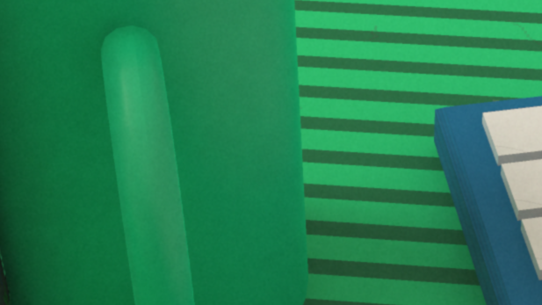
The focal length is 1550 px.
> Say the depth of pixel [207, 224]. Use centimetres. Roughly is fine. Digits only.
30
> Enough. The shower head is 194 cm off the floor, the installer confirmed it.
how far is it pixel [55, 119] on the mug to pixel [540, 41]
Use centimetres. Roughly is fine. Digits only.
17
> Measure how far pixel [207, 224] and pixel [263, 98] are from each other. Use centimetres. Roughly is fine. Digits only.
3
